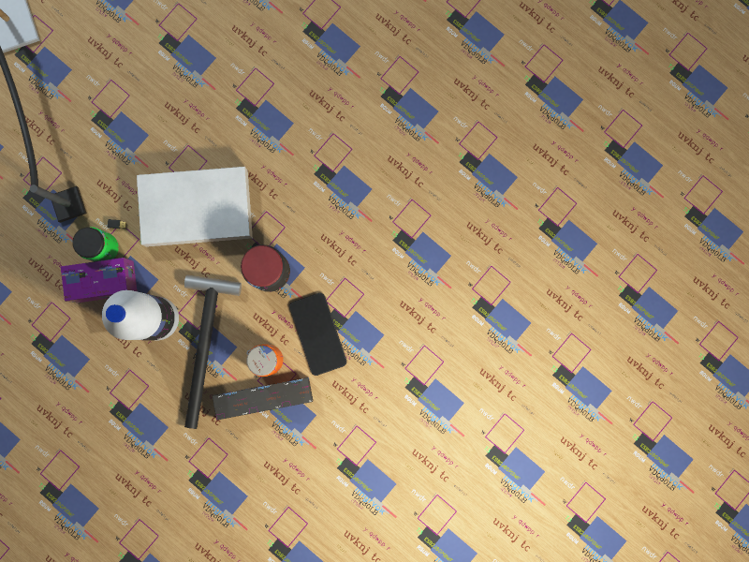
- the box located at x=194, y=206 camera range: 1.88 m
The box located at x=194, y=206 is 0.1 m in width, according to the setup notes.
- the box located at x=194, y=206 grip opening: 0.1 m
